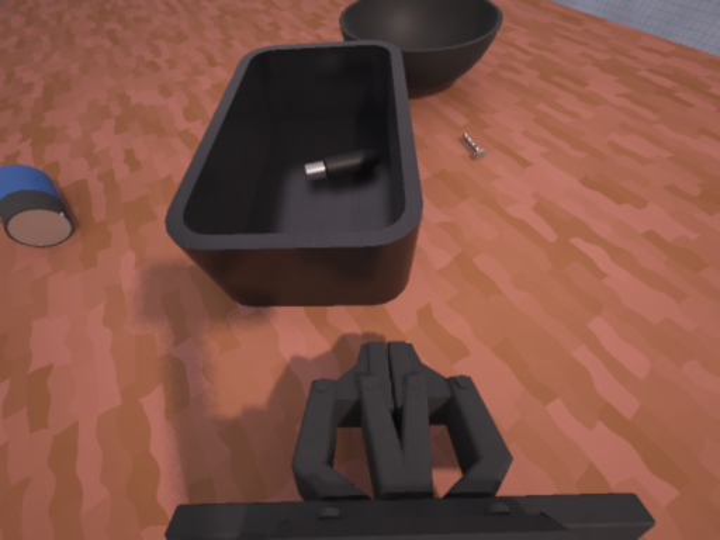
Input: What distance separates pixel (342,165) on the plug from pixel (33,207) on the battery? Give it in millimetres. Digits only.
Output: 165
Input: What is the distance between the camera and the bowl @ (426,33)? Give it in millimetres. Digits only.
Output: 258
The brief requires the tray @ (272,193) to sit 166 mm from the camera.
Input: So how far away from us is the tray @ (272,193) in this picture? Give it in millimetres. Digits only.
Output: 178
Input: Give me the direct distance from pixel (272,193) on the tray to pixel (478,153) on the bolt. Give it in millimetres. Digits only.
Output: 134
